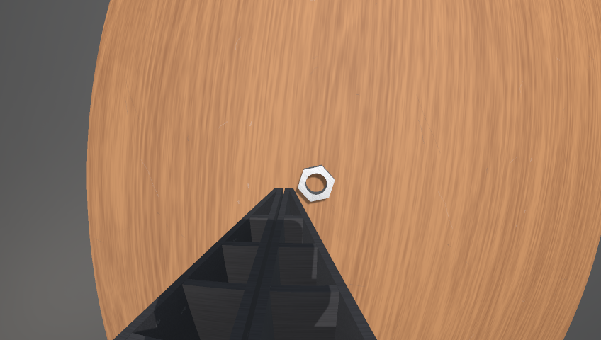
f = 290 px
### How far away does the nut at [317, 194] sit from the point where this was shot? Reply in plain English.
Close to 143 millimeters.

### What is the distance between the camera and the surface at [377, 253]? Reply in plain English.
Roughly 153 millimeters.

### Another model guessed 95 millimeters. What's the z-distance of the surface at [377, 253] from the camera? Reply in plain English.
Looks like 153 millimeters.

